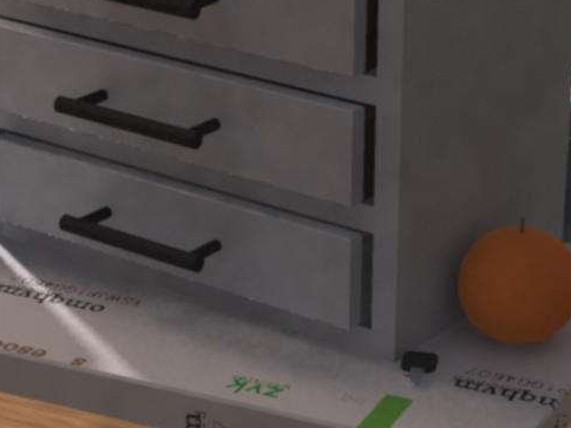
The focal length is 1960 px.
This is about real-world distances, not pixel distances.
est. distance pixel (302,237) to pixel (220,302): 4 inches
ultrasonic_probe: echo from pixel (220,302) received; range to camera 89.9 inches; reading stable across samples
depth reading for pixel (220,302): 89.9 inches
